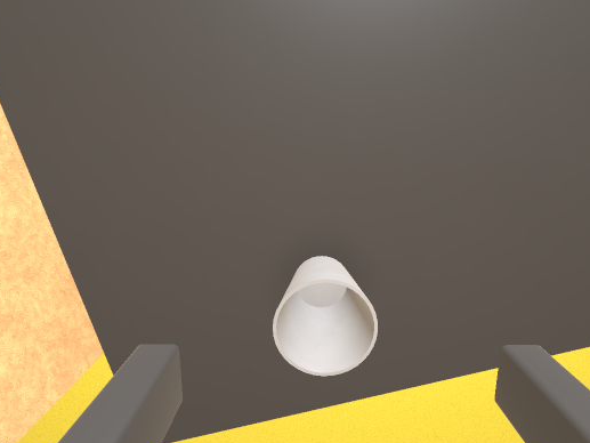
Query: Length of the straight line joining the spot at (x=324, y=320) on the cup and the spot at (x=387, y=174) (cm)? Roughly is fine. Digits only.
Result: 17
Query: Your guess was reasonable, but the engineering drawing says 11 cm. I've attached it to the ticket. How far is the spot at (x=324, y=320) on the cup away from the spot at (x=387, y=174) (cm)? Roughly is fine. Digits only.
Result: 11
